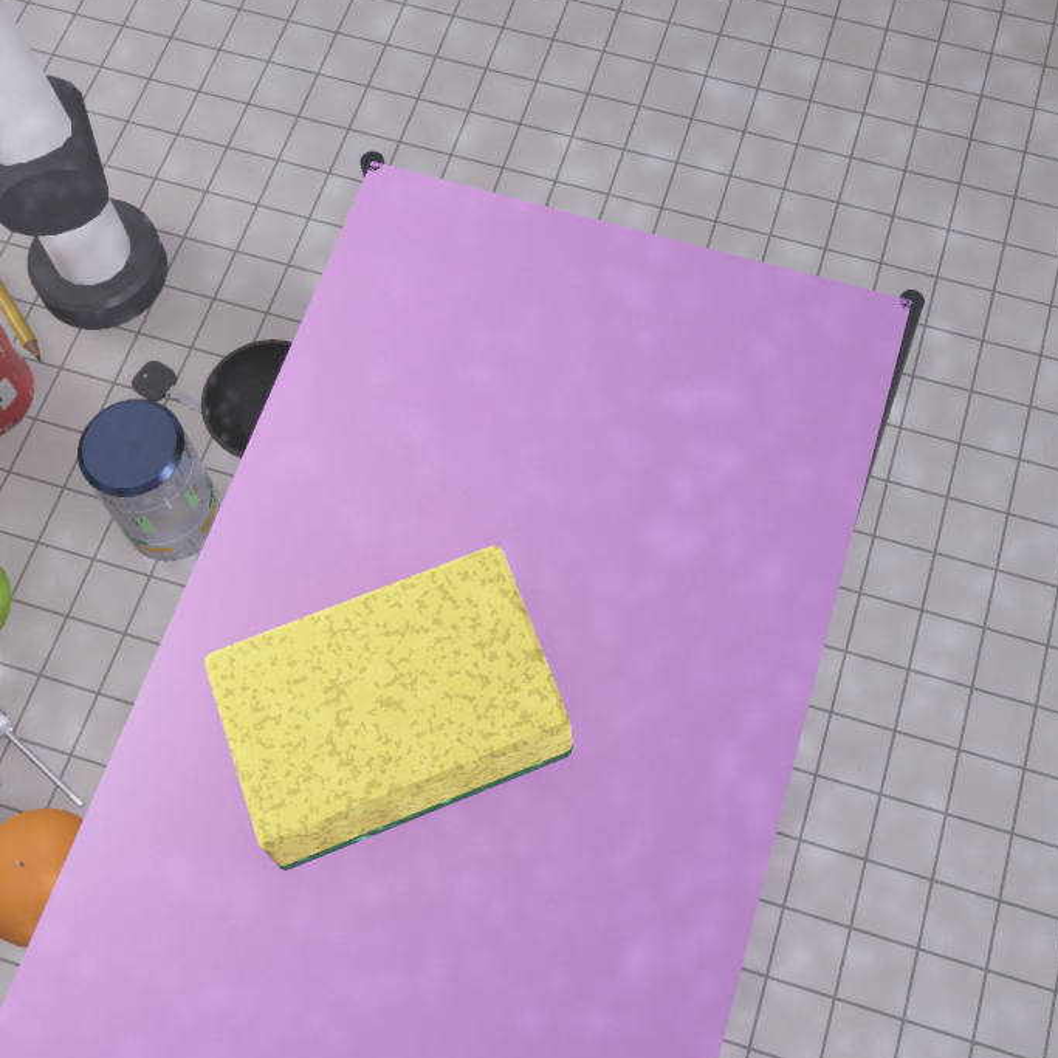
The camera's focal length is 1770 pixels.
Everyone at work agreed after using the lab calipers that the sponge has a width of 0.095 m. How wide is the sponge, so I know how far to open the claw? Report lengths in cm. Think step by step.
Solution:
Real span ≈ 9.5 cm (your figure)
So the width is 9.5 cm.
